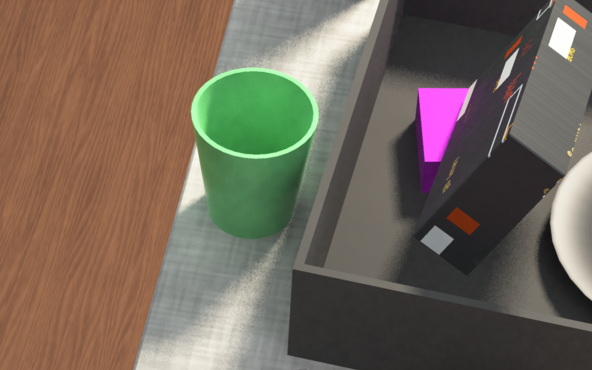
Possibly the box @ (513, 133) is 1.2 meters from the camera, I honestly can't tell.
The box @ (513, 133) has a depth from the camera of 1.43 meters.
